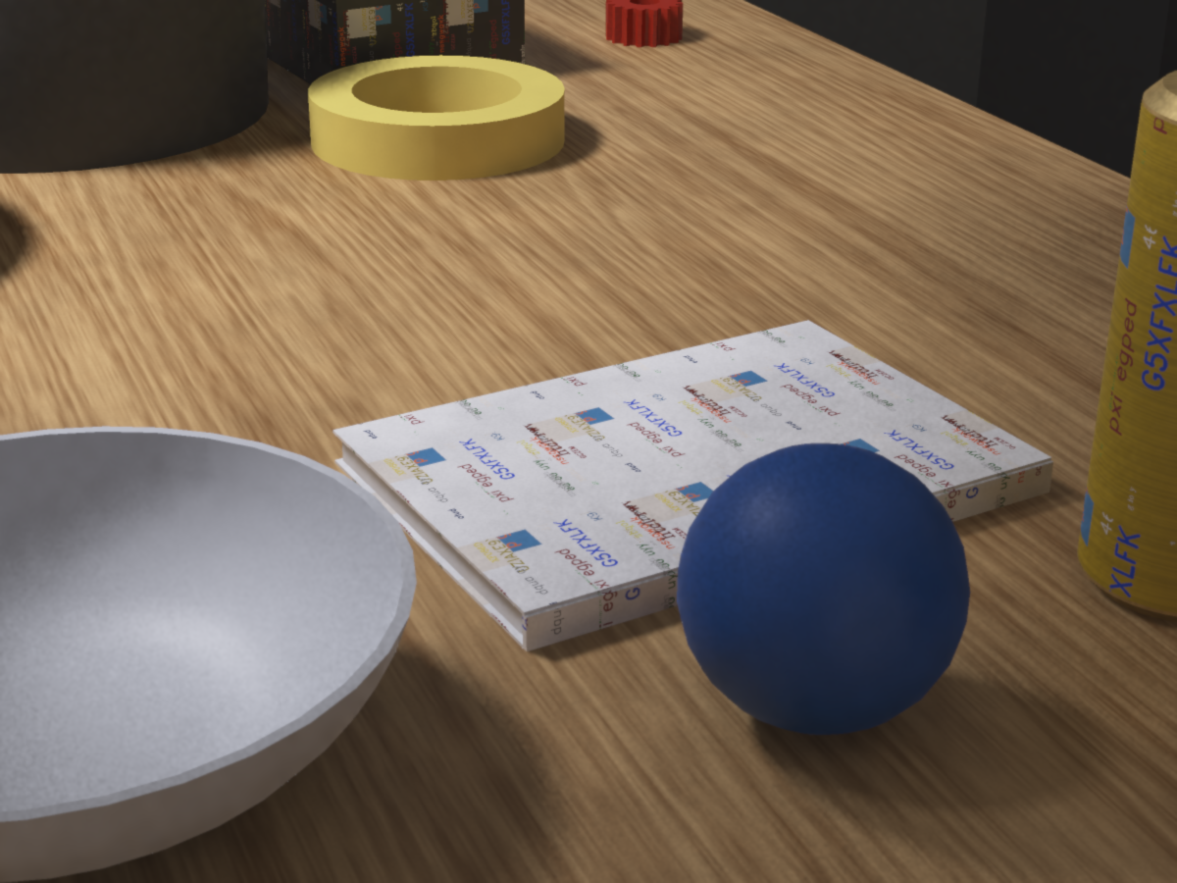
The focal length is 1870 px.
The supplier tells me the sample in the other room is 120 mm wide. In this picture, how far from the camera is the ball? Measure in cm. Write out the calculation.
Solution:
Real span ~ 6.5 cm
Opposite edges: (677, 588), (969, 588)
Apparent span = 969 - 677 = 292 px
Distance = focal length * real span / apparent span = 1870 * 6.5 / 292 = 41.6 cm
